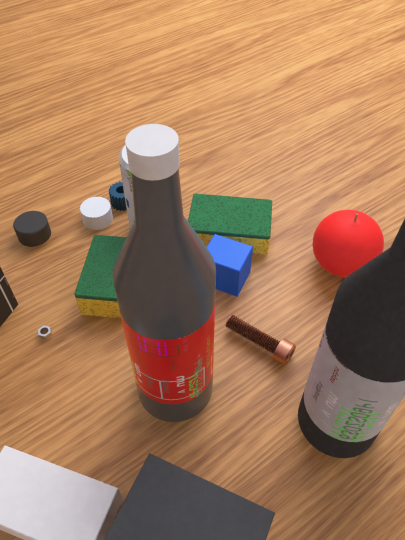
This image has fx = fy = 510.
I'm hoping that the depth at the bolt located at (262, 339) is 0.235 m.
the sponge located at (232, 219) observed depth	0.624 m
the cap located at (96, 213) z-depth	0.648 m
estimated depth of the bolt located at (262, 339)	0.533 m
